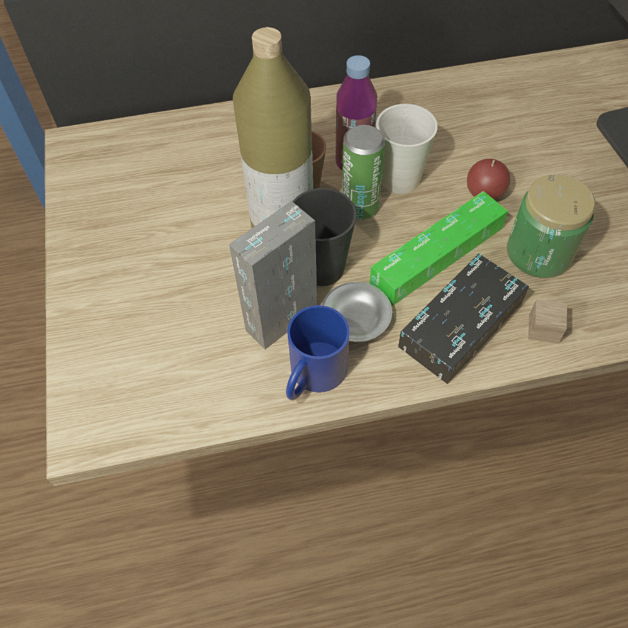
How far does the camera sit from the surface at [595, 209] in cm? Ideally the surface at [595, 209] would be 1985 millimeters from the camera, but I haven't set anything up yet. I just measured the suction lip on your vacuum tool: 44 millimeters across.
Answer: 99.1 cm.
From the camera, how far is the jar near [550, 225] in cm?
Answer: 84.4 cm.
